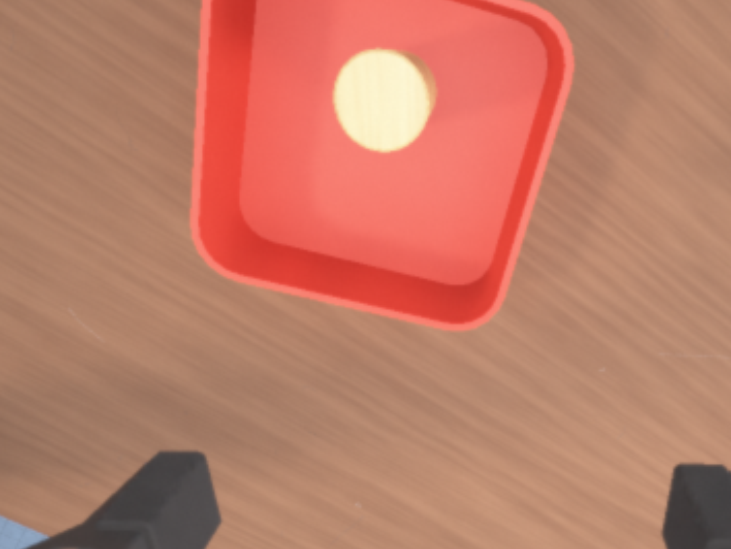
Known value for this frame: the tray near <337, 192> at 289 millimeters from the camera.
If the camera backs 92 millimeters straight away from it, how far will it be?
It works out to 381 millimeters.
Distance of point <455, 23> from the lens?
Depth: 256 millimeters.
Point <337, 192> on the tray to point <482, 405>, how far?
I get 141 millimeters.
